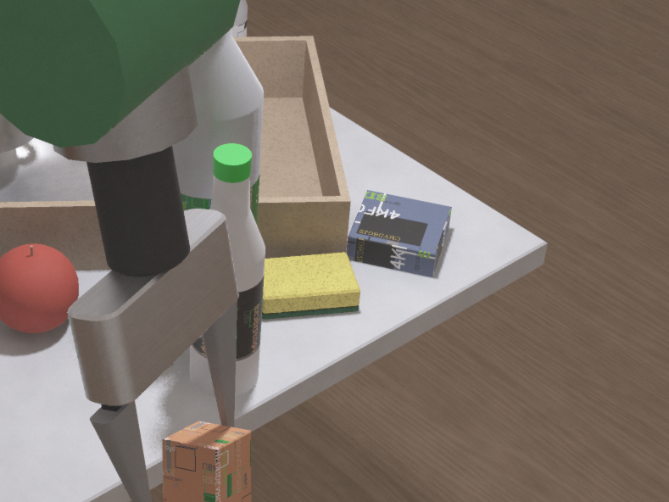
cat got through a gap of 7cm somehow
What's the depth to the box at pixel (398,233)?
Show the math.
Real size: about 8.6 cm
Edge pixels: (354, 223), (443, 242)
Apparent size = sqrt((443 - 354)^2 + (242 - 223)^2) = 91 px
Focal length: about 1620 px
Depth = focal length * real size / apparent size = 1620 * 8.6 / 91 = 153.1 cm
